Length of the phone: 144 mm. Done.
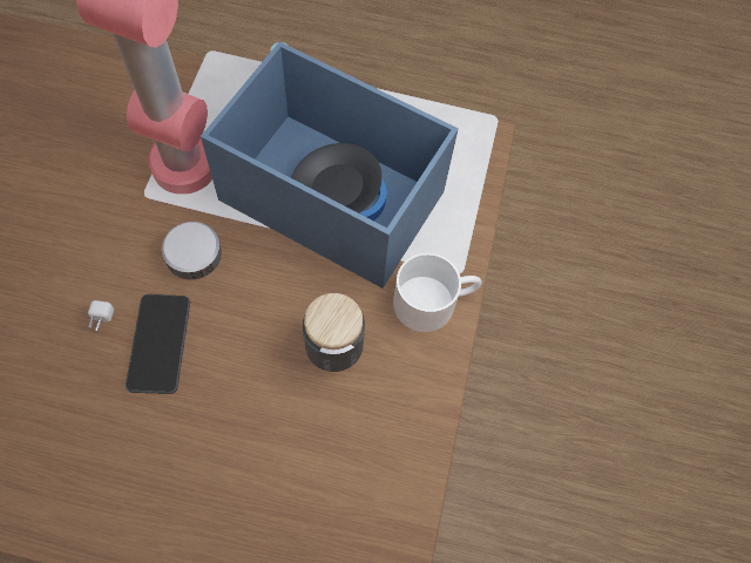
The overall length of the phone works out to 144 mm.
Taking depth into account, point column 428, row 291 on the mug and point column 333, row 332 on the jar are 199 mm apart.
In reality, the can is 79 mm wide.
